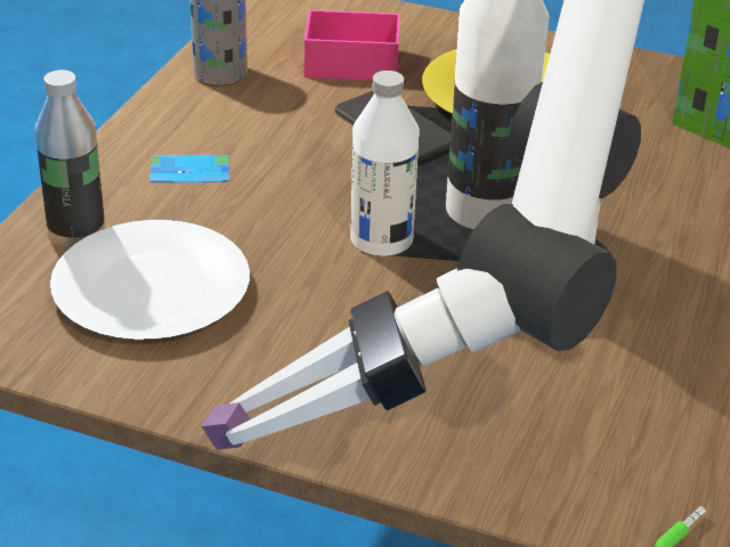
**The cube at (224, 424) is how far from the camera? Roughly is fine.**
46 inches

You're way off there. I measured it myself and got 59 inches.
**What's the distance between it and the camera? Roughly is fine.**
59 inches

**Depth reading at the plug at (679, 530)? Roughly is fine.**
62 inches

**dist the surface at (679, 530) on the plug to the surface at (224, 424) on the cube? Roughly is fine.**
19 inches

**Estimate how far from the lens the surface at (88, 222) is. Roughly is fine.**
77 inches

